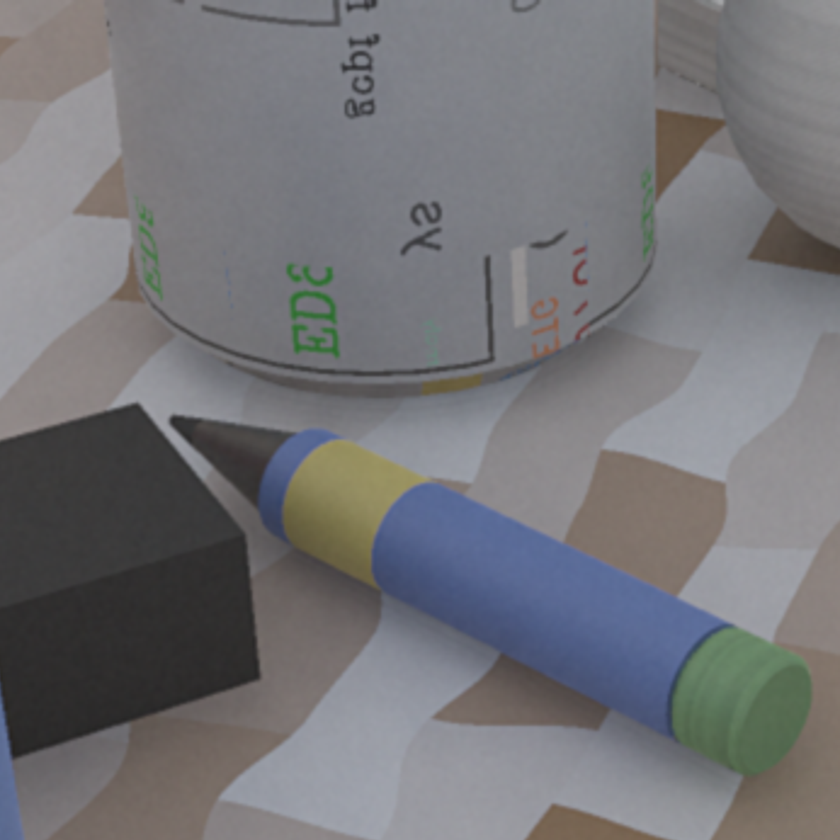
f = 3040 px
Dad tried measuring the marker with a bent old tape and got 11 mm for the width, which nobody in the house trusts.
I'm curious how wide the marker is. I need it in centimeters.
Approx. 1.5 centimeters
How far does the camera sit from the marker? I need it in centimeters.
Approx. 37.3 centimeters
